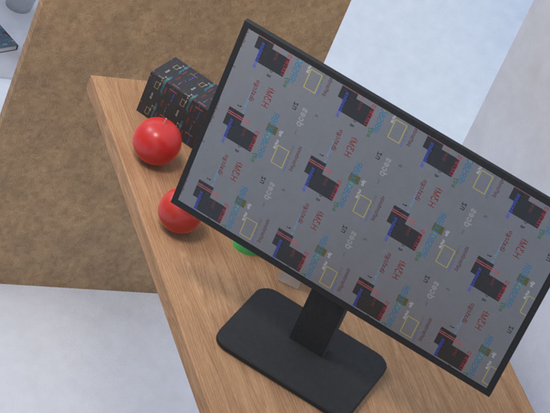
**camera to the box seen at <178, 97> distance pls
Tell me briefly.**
I'd say 3.55 m.

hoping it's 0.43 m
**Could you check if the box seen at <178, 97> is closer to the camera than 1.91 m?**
No

